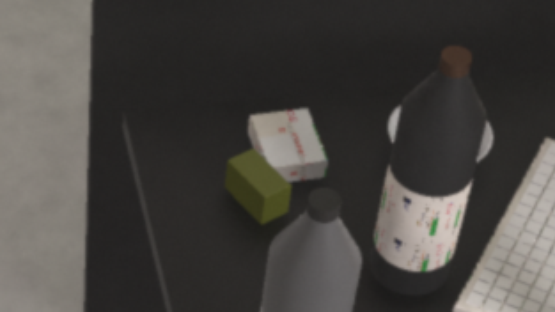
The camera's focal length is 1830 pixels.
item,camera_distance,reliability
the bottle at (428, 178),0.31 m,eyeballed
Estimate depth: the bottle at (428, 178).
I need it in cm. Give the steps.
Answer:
Actual span ≈ 8.3 cm
Opposite edges: (391, 160), (470, 180)
Span in the image = √((470 - 391)² + (180 - 160)²) = 81 px
Distance from the camera = focal length × actual span / span in the image = 1830 × 8.3 / 81 = 187.5 cm
